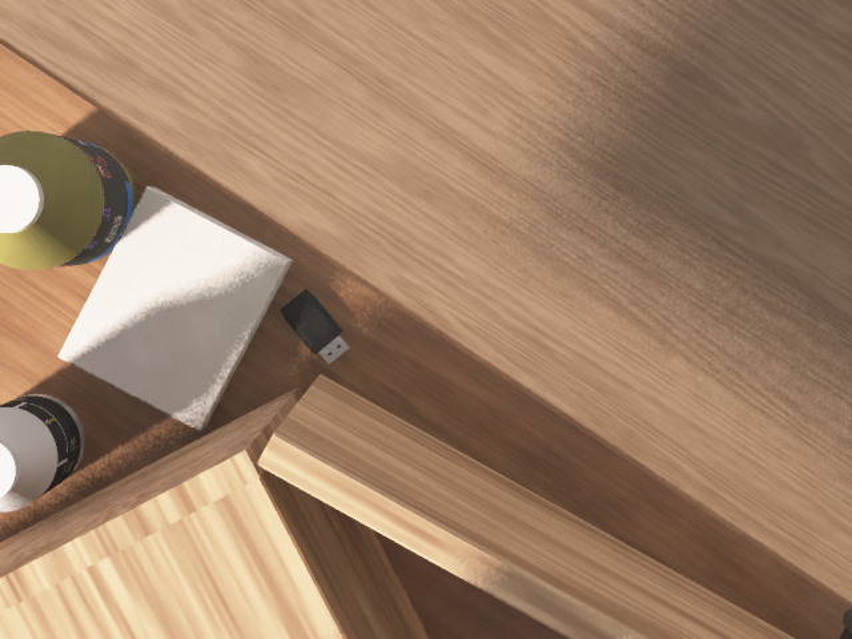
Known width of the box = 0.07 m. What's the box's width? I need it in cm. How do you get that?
True size = 7.0 cm (as stated)
No estimate is needed, so the answer is 7.0 cm.
